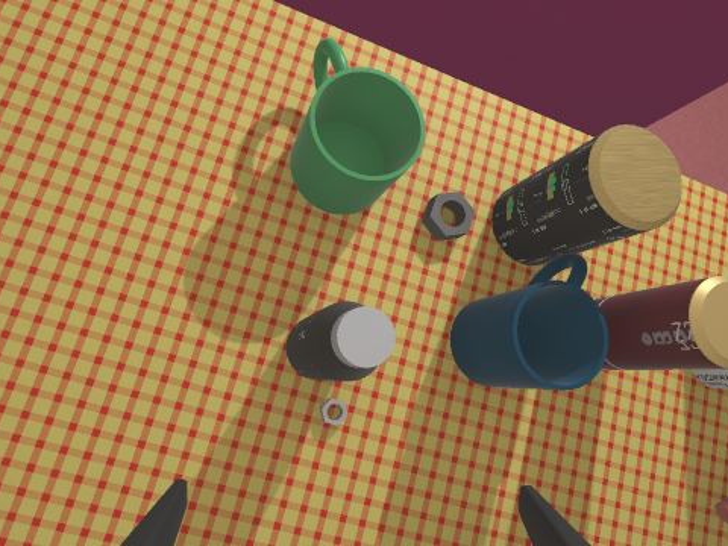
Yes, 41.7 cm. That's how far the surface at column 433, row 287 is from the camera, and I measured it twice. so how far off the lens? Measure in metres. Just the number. 0.417
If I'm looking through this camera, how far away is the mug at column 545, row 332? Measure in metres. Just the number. 0.407
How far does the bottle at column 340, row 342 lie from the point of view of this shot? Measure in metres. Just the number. 0.269
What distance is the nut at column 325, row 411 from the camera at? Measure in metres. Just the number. 0.37
